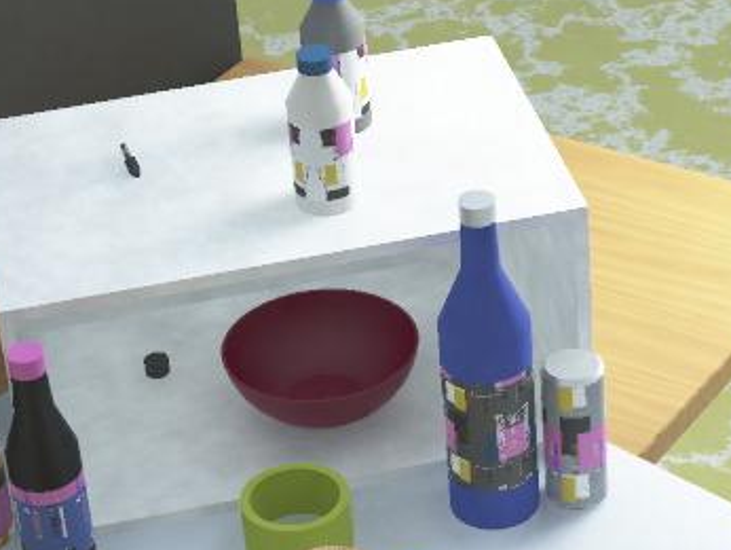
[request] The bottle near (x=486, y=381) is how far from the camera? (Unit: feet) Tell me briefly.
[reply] Seen from the camera, the bottle near (x=486, y=381) lies at a depth of 7 ft.
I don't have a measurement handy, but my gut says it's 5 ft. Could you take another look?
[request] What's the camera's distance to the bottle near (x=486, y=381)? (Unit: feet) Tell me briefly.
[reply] Relative to the camera, the bottle near (x=486, y=381) sits at a depth of 7 ft.
